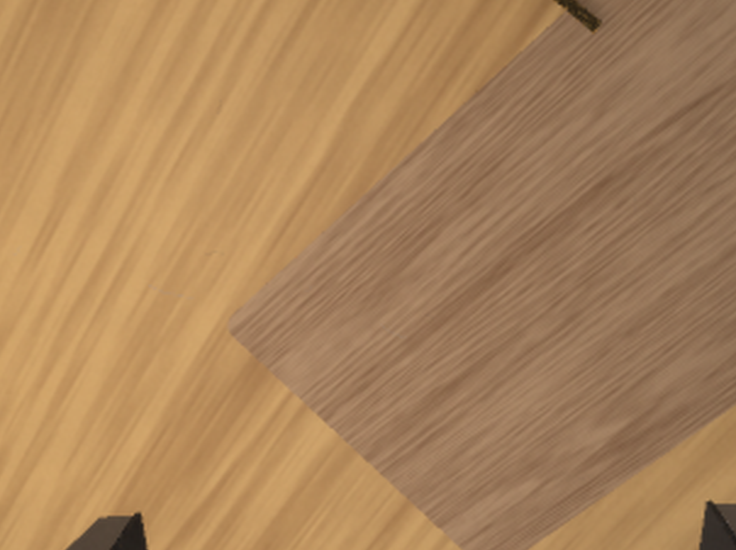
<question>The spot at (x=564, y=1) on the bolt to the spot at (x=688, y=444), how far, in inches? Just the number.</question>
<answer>8.8</answer>
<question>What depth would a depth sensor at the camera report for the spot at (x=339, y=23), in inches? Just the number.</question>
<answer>11.8</answer>
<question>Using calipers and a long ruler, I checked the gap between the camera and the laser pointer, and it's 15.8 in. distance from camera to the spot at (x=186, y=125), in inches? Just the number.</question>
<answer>12.6</answer>
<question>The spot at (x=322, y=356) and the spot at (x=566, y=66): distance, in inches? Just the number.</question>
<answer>6.8</answer>
